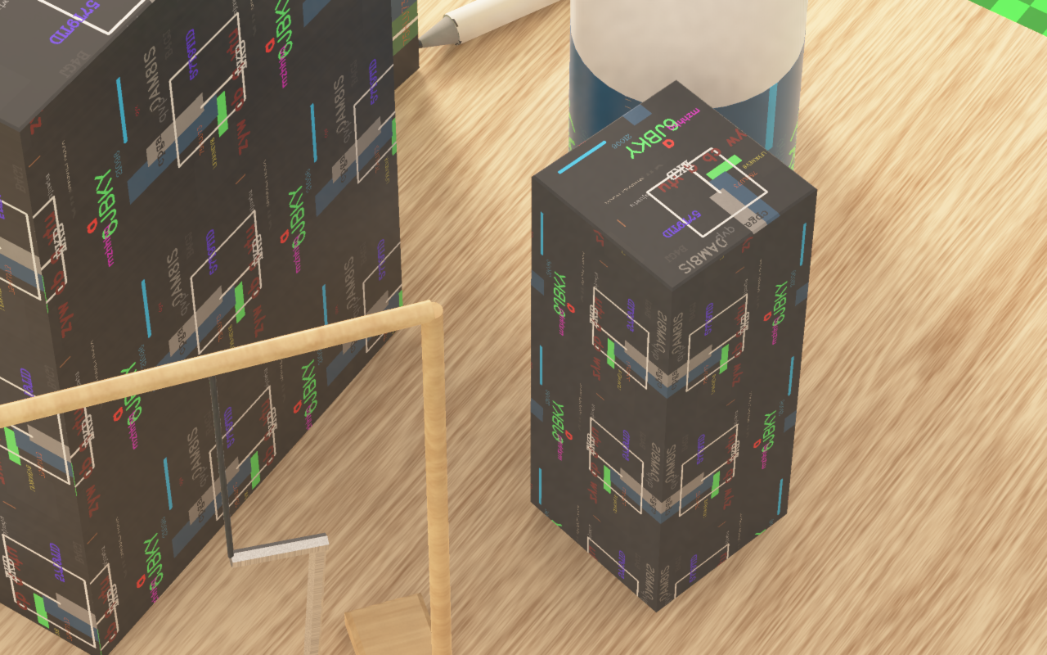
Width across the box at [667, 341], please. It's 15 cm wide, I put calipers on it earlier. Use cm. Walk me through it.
Physical size: about 15.0 cm (as stated)
So the width is 15.0 cm.
